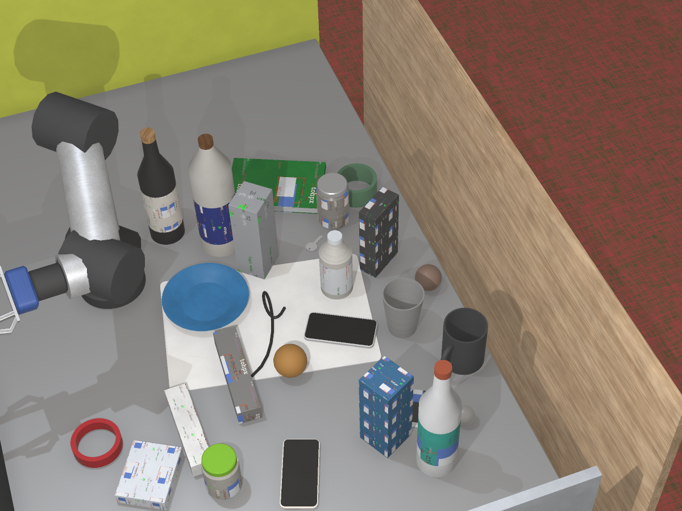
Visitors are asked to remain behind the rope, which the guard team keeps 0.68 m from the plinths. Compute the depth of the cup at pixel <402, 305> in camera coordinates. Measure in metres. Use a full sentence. Measured from the camera, the cup at pixel <402, 305> is 2.39 m away.
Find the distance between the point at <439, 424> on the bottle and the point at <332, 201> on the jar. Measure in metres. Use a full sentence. The direct distance between the point at <439, 424> on the bottle and the point at <332, 201> on the jar works out to 0.65 m.
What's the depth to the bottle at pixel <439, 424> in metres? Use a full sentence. The scene depth at the bottle at pixel <439, 424> is 2.03 m.
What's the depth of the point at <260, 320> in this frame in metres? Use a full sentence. The range from the camera to the point at <260, 320> is 2.41 m.
